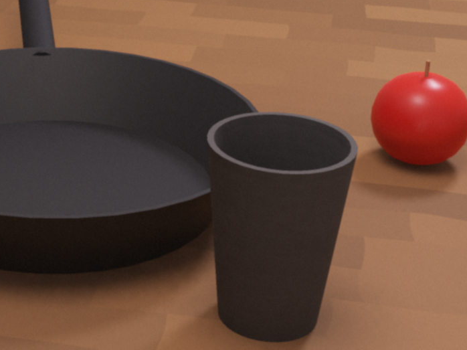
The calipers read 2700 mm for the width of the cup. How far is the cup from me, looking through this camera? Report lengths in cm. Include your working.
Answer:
2700 mm can't be right, so I'll go by the picture.
Physical span ≈ 5.8 cm
Endpoints: (212, 211), (336, 241)
Span in the image = √((336 - 212)² + (241 - 211)²) = 128 px
Focal length ≈ 1240 px
Depth = focal length × physical span / span in the image = 1240 × 5.8 / 128 = 56.2 cm
